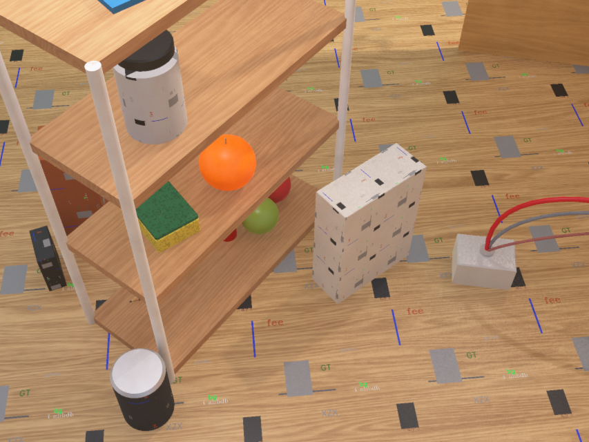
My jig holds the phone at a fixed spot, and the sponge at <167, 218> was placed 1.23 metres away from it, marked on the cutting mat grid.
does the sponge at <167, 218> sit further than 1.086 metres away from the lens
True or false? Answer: true
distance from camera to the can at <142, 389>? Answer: 1.207 metres
